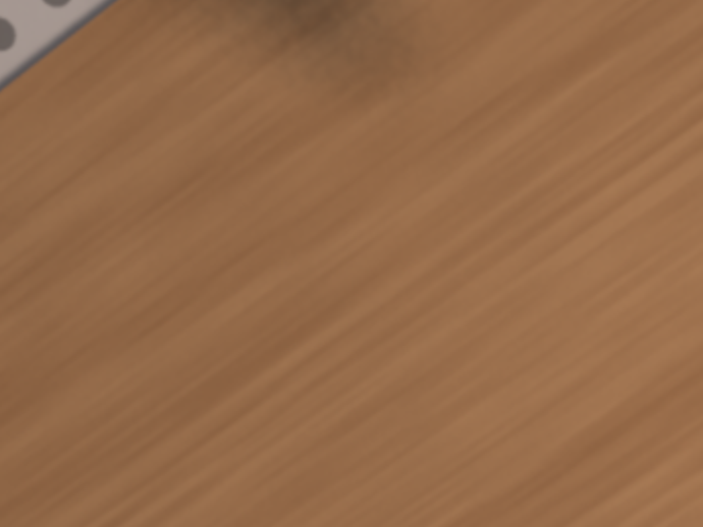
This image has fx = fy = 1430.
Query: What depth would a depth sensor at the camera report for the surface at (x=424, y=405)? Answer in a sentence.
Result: The depth is 19.7 centimetres.
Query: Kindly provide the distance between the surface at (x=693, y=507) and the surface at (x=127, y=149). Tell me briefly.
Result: Around 9.1 centimetres, point to point.
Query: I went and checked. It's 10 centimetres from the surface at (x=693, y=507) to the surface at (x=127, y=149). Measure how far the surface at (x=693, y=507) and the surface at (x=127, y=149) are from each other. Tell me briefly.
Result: 10 centimetres
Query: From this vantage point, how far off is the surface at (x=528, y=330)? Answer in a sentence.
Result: The depth is 21.2 centimetres.
